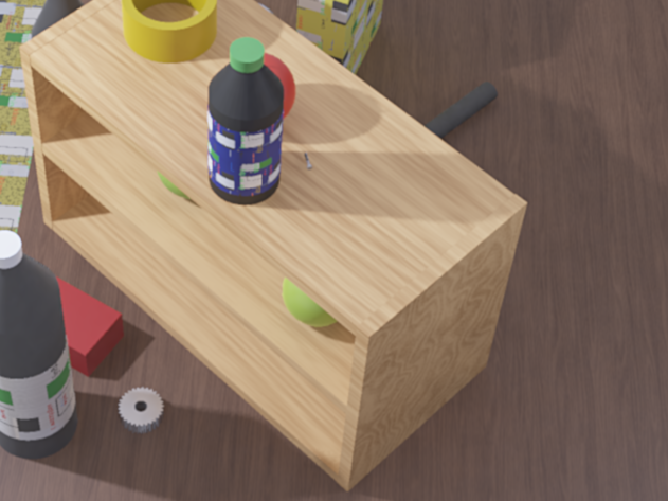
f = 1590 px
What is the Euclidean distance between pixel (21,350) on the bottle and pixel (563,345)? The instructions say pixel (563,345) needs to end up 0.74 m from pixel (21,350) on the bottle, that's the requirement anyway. ~0.62 m
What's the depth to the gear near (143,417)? ~1.65 m
